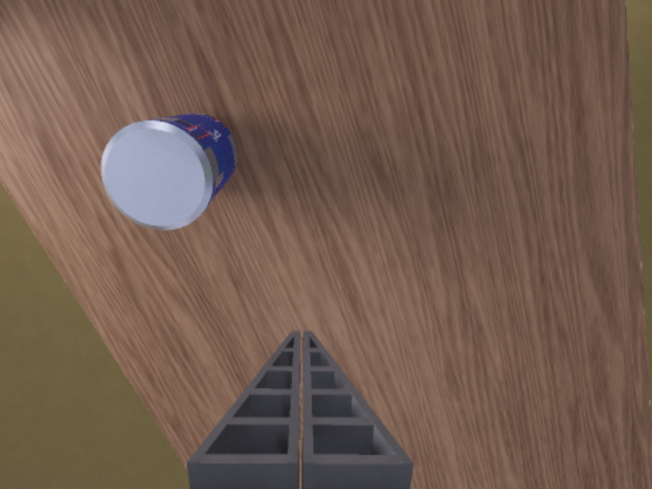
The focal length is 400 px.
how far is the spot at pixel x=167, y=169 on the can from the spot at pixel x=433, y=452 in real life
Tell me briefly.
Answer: 45.3 cm
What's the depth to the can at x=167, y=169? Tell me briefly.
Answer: Close to 22.9 cm.
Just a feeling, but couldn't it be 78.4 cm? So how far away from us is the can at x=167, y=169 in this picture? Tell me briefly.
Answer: Around 22.9 cm.
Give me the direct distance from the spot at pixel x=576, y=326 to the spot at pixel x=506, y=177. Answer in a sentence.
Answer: They're about 19.2 cm apart.
